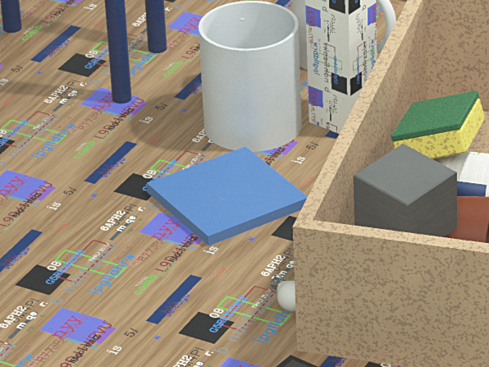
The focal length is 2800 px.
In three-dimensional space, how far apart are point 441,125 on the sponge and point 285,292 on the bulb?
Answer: 19 cm.
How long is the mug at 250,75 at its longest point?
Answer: 14 cm.
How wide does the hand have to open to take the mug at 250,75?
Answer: 9 cm.
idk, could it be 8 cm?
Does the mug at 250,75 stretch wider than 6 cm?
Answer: Yes.
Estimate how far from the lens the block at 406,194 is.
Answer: 222 cm.
